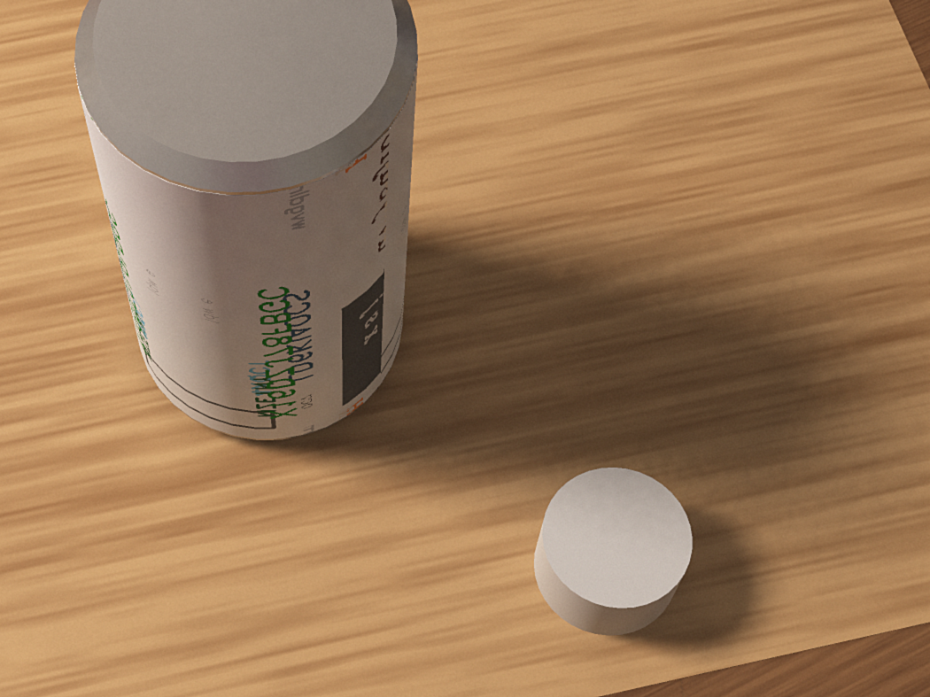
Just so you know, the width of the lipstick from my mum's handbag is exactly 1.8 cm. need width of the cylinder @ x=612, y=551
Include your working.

Distance from the camera ≈ 39.5 cm
Endpoints: (544, 517), (678, 584)
Apparent size = √((678 - 544)² + (584 - 517)²) = 150 px
Focal length ≈ 1770 px
Actual size = distance from the camera · apparent size / focal length = 39.5 · 150 / 1770 = 3.3 cm
